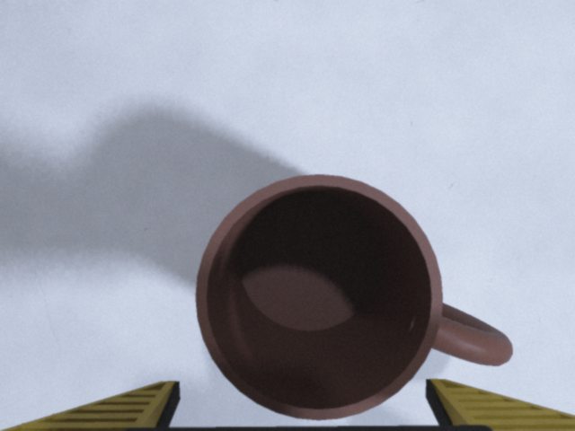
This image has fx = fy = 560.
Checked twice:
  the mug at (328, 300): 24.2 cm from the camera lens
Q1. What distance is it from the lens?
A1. 24.2 cm

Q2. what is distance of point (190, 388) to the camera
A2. 24.8 cm

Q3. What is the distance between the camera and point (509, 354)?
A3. 17.1 cm

